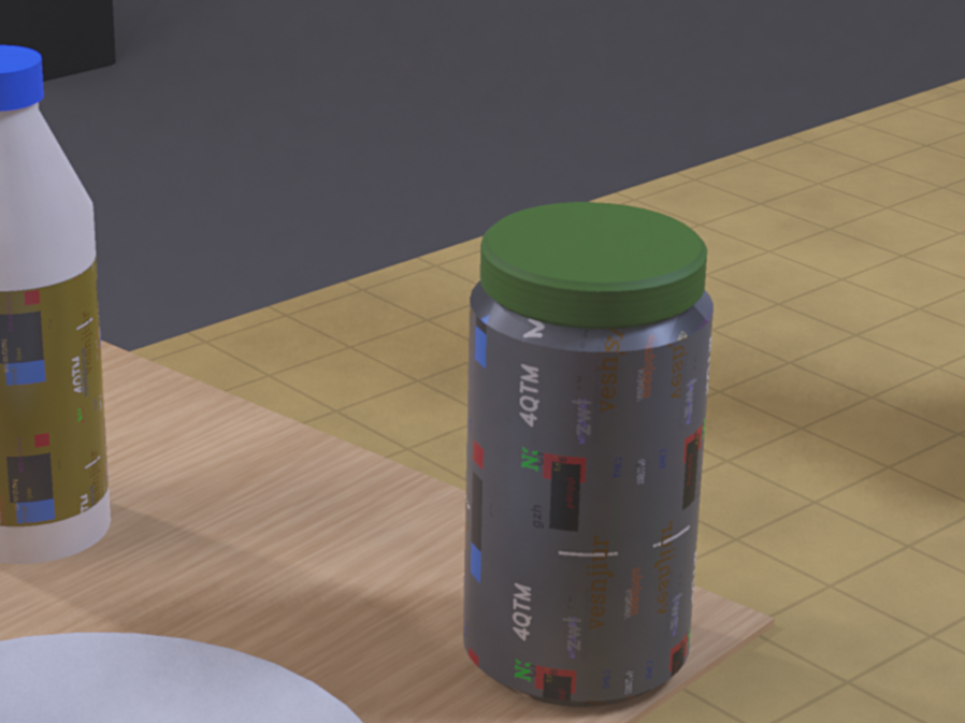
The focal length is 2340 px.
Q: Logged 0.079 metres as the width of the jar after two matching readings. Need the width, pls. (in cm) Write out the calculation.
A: Real size ≈ 7.9 cm (given)
So the width is 7.9 cm.
